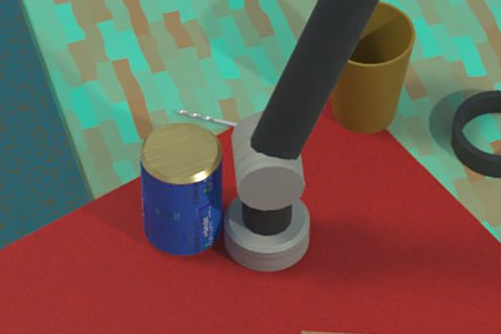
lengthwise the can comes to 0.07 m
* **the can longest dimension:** 0.07 m
